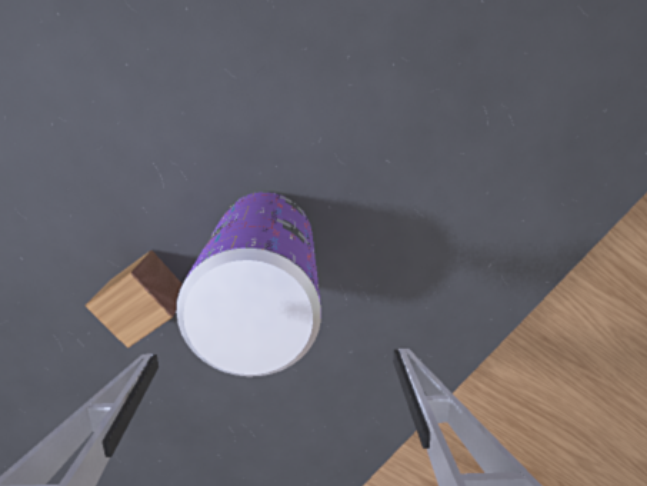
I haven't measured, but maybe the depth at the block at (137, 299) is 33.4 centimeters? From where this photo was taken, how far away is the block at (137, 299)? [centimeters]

27.3 centimeters

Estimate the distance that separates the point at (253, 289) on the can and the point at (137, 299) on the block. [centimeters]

12.2 centimeters

